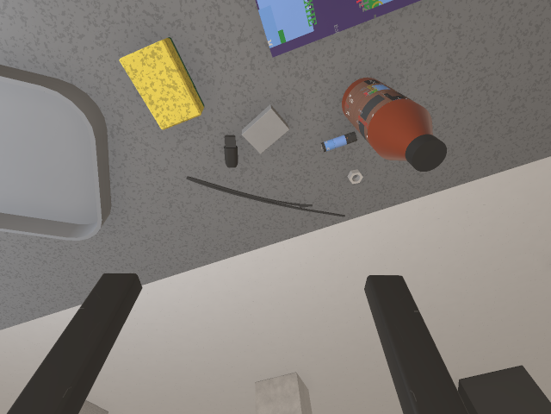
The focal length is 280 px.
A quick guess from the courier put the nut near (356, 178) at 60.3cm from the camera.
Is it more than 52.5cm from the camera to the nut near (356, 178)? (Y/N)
N
